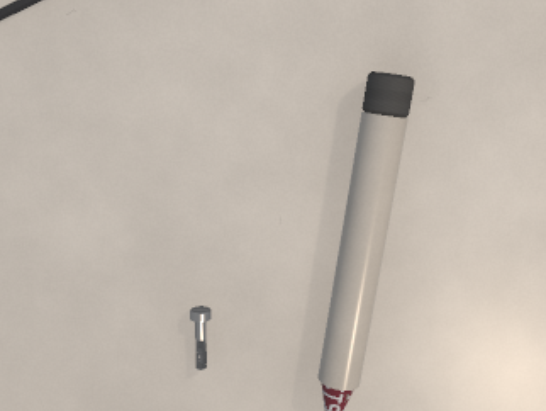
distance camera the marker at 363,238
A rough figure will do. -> 19 cm
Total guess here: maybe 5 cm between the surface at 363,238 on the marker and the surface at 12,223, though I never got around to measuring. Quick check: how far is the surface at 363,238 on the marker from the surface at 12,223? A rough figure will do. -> 12 cm
